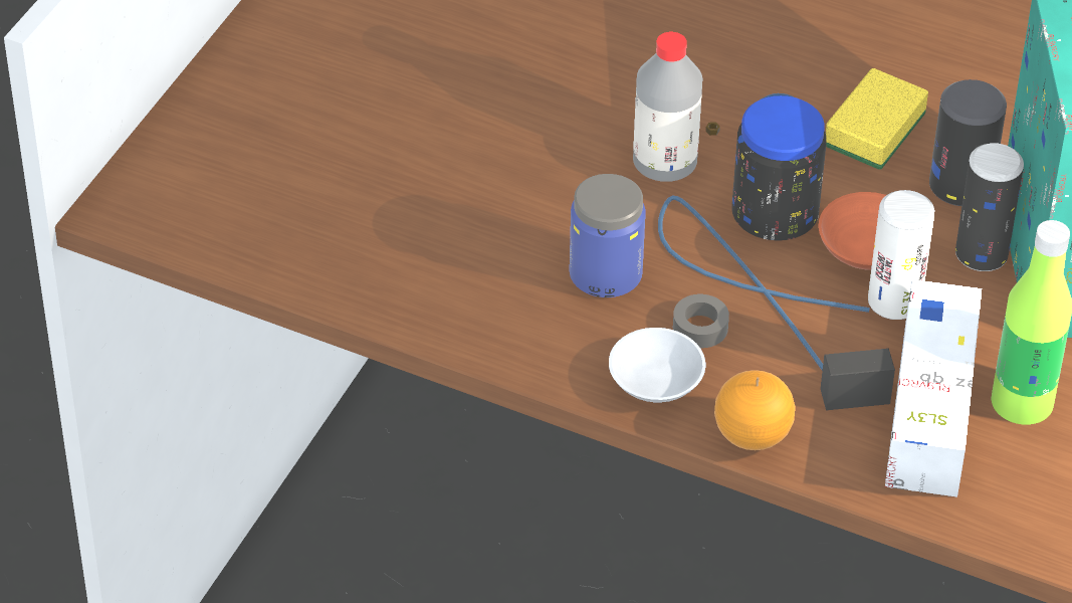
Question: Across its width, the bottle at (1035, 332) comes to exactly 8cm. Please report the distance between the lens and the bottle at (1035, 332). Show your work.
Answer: True span = 8.0 cm (from the question)
Endpoints: (1004, 316), (1068, 328)
Span in the image = √((1068 − 1004)² + (328 − 316)²) = 65 px
Focal length ≈ 3080 px
Distance from the camera = focal length × true span ÷ span in the image = 3080 × 8.0 ÷ 65 = 379.1 cm
